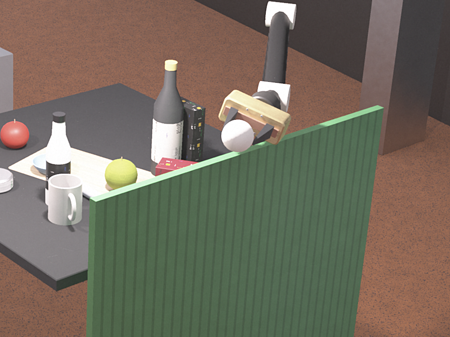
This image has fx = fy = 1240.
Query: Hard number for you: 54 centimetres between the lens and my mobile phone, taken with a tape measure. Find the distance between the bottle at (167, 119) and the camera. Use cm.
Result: Somewhere near 309 centimetres.
